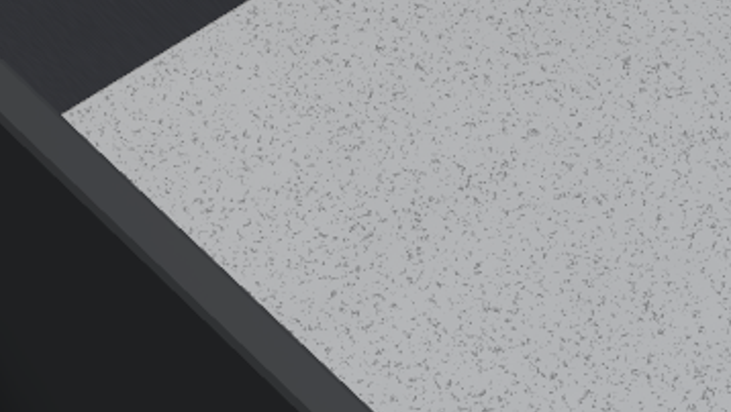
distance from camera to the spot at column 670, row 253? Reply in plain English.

Relative to the camera, the spot at column 670, row 253 sits at a depth of 87.2 centimeters.

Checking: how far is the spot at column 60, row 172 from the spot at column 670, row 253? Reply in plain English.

Going straight from the spot at column 60, row 172 to the spot at column 670, row 253 covers 47.7 centimeters.

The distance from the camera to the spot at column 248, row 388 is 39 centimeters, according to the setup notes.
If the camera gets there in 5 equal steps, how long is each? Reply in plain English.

That would be 7.8 centimeters.

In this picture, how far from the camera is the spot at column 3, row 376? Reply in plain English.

The spot at column 3, row 376 sits 50.3 centimeters from the camera.

